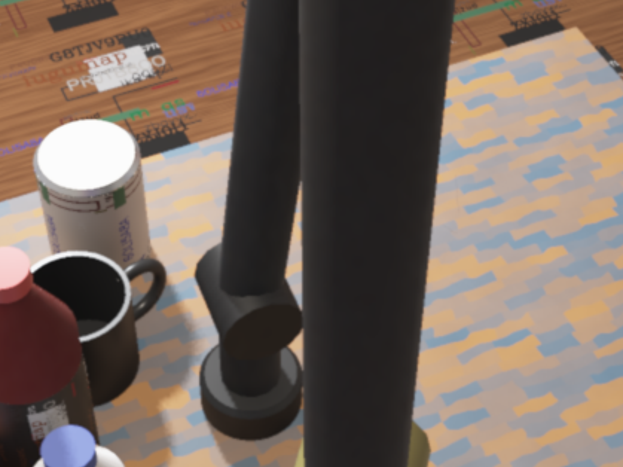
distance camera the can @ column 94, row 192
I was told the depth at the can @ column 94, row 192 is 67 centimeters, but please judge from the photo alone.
92 centimeters or so.
